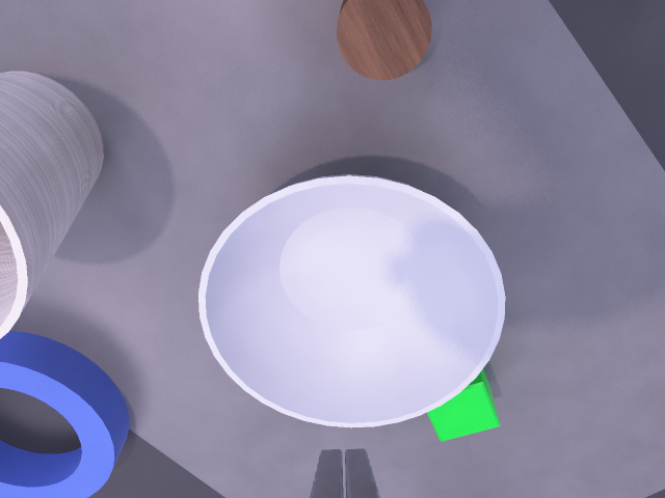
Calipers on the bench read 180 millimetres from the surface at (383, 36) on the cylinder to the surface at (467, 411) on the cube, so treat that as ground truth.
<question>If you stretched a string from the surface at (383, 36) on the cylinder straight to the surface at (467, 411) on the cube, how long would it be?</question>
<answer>180 millimetres</answer>
